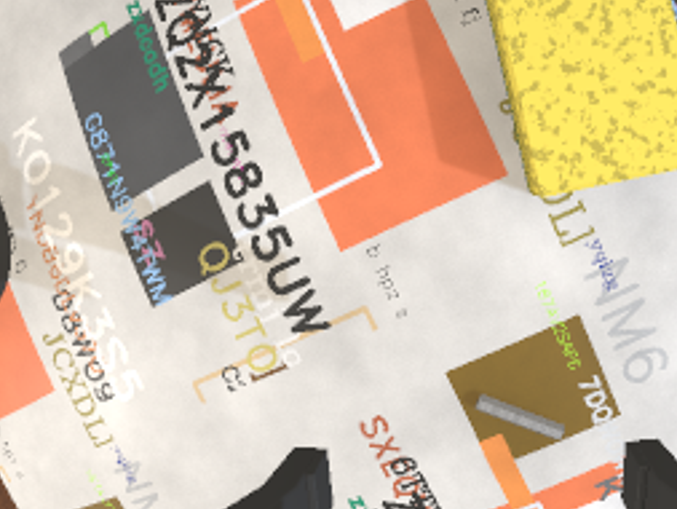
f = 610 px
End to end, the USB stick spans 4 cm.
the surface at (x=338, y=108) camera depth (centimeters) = 27.4
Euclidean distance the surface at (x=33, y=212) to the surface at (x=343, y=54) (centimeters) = 19.7
